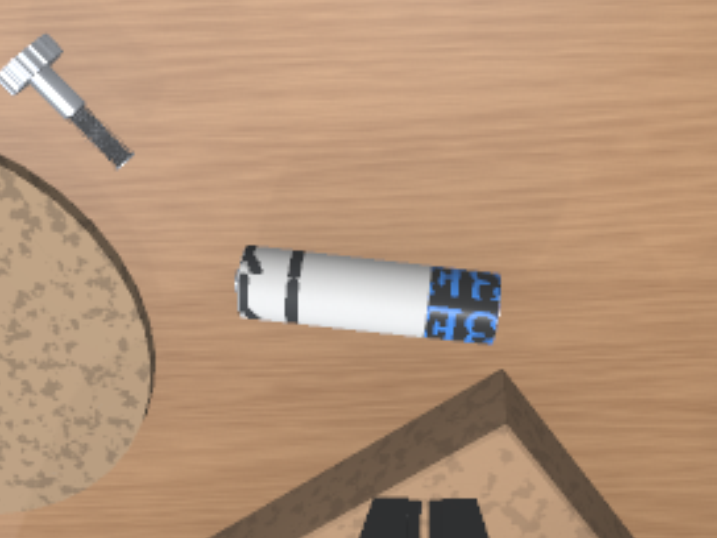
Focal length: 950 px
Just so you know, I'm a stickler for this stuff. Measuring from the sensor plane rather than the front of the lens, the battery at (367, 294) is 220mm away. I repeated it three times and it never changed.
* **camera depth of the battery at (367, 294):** 220mm
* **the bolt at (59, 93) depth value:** 214mm
